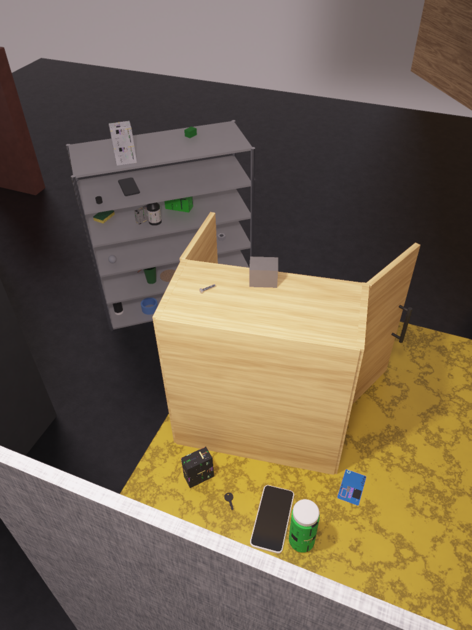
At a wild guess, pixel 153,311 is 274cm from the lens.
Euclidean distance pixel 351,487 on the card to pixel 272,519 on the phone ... 22cm
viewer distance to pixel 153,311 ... 303cm
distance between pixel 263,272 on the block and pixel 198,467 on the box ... 51cm
